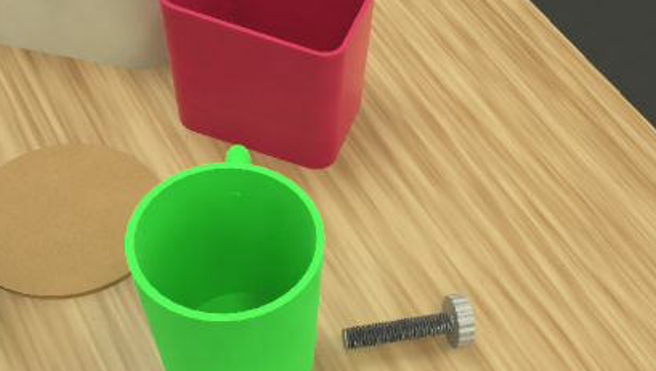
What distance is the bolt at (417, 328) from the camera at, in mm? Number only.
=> 344
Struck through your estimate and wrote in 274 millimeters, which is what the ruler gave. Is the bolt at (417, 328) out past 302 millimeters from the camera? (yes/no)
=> No
